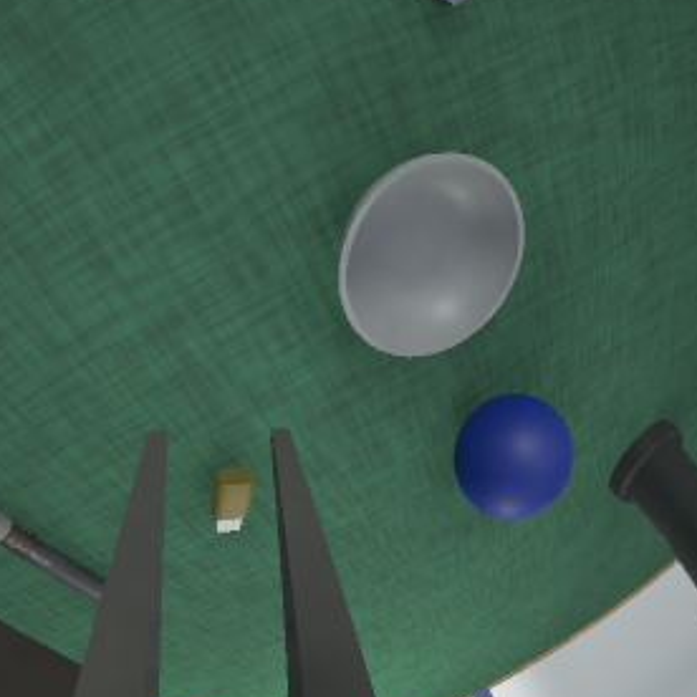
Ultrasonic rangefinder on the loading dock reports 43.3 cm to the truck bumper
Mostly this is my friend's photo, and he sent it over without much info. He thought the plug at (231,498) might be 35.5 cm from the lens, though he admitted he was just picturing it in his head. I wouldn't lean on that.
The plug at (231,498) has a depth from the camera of 26.6 cm.
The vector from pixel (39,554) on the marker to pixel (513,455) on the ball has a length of 26.1 cm.
